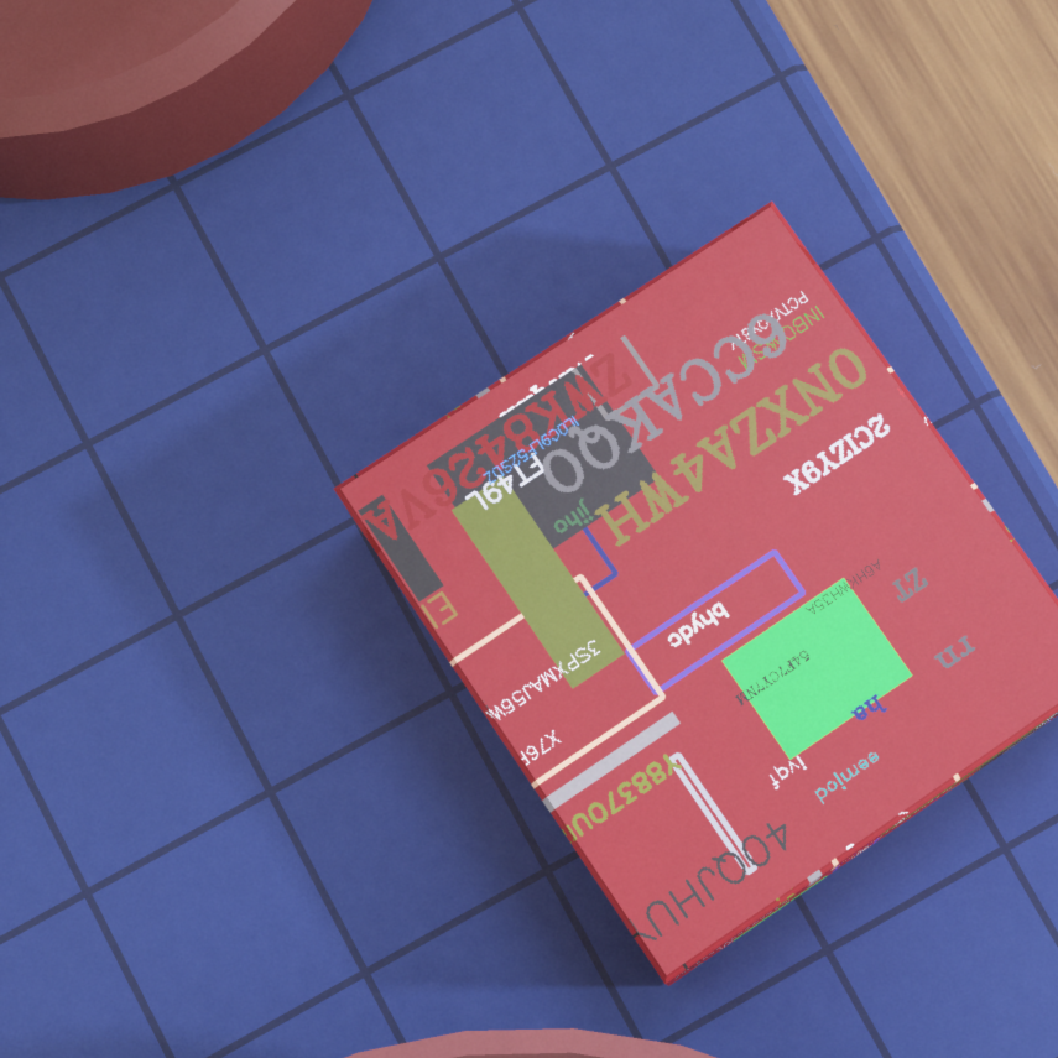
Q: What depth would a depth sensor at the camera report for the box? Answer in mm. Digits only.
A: 341
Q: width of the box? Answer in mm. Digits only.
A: 73
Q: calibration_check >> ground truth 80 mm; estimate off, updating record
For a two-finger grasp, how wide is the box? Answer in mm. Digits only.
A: 80
